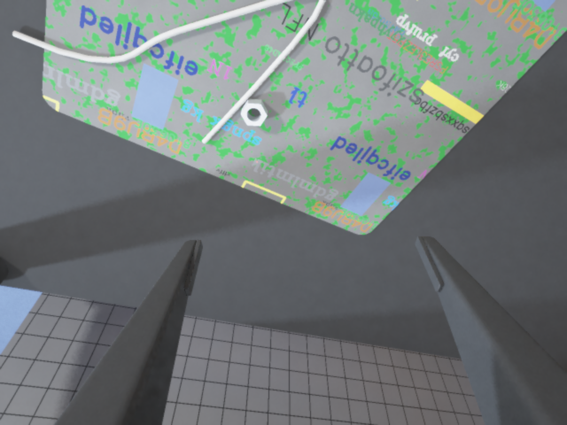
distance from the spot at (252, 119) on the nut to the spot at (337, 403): 0.58 metres
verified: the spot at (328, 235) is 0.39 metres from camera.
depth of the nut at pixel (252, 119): 0.29 metres
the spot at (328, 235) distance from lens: 0.39 metres
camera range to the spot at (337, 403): 0.64 metres
